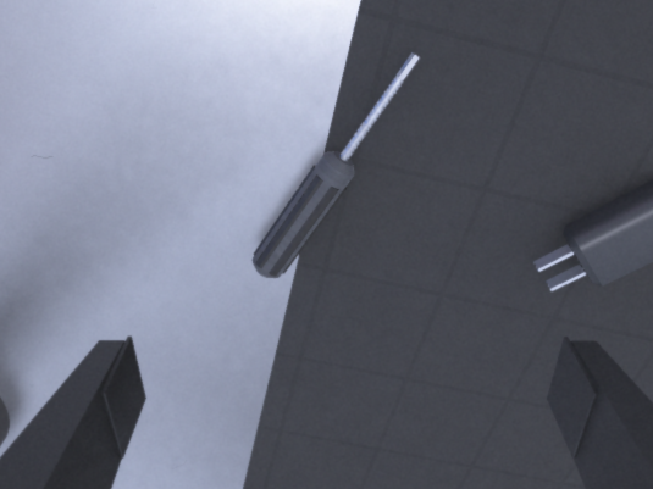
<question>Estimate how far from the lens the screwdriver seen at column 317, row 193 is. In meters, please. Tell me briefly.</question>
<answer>0.221 metres from the camera.</answer>
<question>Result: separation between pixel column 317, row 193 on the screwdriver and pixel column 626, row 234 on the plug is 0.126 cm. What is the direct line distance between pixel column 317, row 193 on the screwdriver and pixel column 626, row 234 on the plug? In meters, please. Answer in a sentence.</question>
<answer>Roughly 0.126 metres. The 0.126 cm figure must have the wrong number or unit.</answer>
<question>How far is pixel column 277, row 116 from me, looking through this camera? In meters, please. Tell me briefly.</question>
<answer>Estimated at 0.222 metres.</answer>
